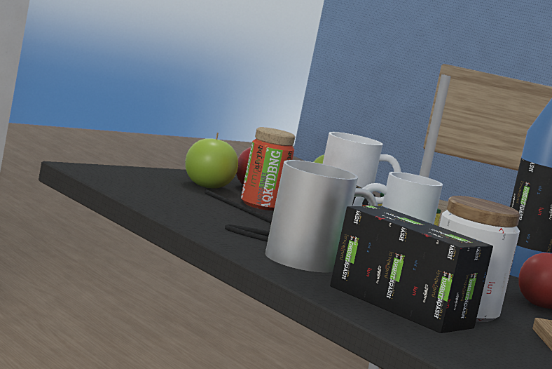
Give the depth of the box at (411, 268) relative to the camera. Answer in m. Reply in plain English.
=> I'd estimate 1.34 metres.
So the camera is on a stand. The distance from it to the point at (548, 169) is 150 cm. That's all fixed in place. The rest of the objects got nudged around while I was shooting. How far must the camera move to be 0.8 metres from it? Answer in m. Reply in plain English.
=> It works out to 0.7 metres.
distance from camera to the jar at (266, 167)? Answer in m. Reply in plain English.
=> Depth: 1.6 metres.
